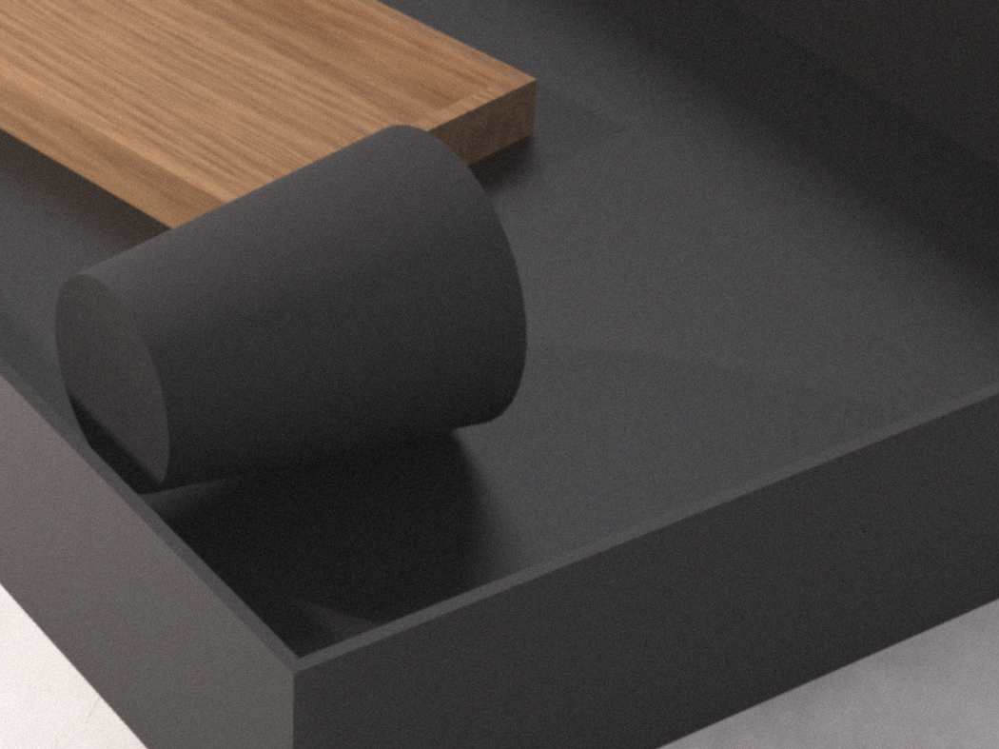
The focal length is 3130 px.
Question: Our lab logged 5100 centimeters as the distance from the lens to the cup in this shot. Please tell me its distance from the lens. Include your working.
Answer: 5100 centimeters can't be right, so I'll go by the picture.
Real size ≈ 13.2 cm
Opposite edges: (58, 354), (513, 258)
Size in pixels = √((513 − 58)² + (354 − 258)²) = 465 px
Distance from the camera = focal length × real size ÷ size in pixels = 3130 × 13.2 ÷ 465 = 88.9 cm
